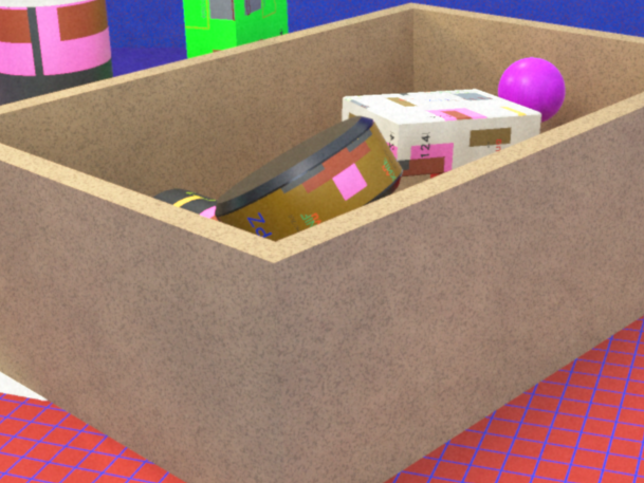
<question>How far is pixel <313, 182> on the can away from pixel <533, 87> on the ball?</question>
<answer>23.8cm</answer>
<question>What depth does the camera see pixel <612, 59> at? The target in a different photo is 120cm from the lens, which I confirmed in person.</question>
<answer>71.8cm</answer>
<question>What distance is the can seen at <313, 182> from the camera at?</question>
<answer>50.2cm</answer>
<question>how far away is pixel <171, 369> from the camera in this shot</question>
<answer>48.5cm</answer>
